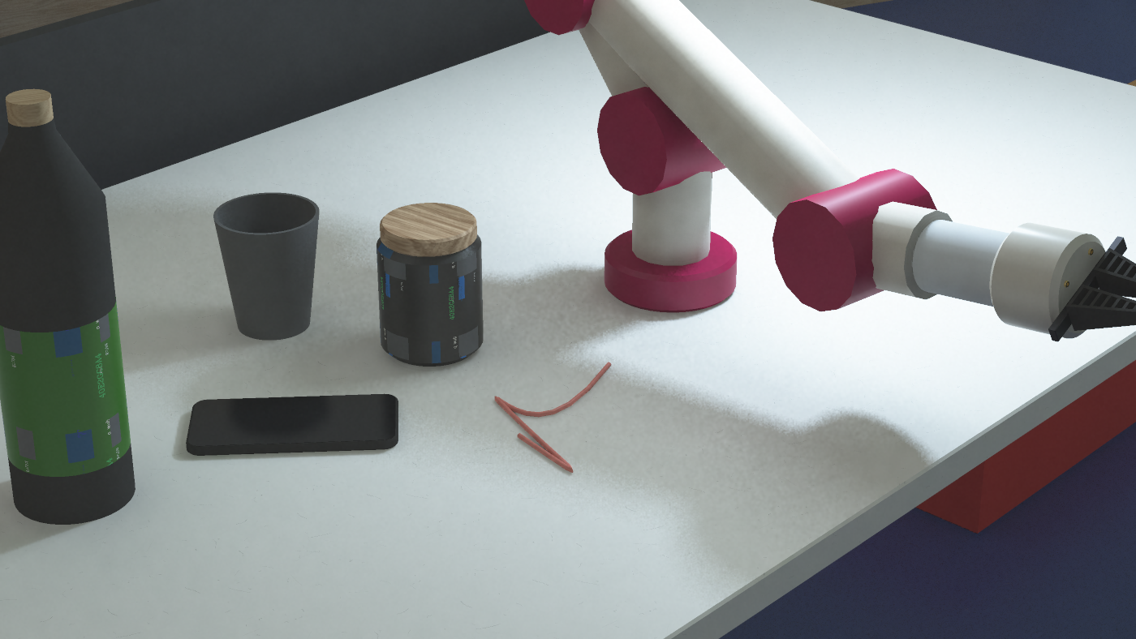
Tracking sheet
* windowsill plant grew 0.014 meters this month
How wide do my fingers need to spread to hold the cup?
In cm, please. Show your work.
Depth ≈ 180.6 cm
Edges: (223, 262), (314, 269)
Size in the image = √((314 − 223)² + (269 − 262)²) = 91 px
Focal length ≈ 2180 px
Actual size = depth × size in the image ÷ focal length = 180.6 × 91 ÷ 2180 = 7.5 cm
